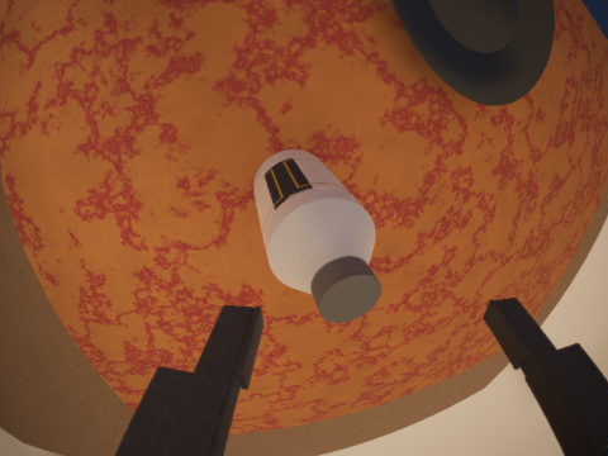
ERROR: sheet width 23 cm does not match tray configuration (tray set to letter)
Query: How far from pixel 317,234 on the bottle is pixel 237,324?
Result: Around 5.5 cm.
